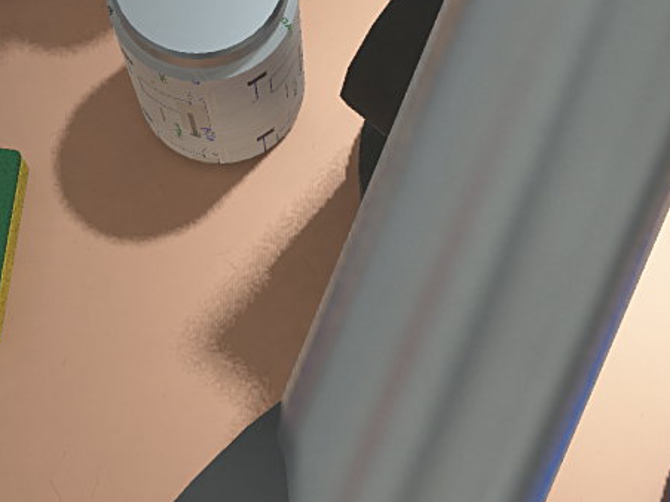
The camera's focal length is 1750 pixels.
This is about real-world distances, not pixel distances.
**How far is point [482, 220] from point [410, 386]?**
around 1.9 inches

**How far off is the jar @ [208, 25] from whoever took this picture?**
around 28.4 inches

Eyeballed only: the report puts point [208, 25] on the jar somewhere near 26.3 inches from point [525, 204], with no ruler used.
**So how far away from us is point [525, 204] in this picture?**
around 18.1 inches

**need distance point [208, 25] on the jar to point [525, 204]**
around 11.5 inches

